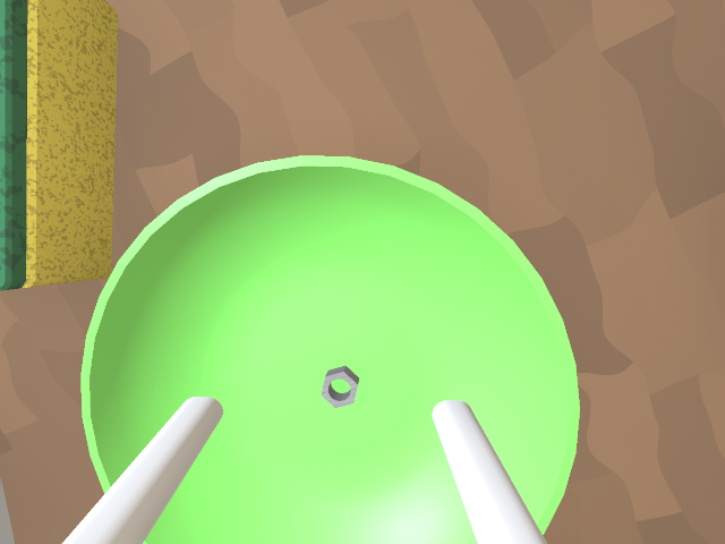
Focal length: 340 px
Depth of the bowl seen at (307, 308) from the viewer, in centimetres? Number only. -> 13.3
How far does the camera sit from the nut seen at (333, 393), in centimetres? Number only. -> 13.2
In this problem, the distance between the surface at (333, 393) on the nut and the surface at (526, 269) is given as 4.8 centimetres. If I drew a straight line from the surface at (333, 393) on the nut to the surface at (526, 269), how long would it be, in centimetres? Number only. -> 4.8
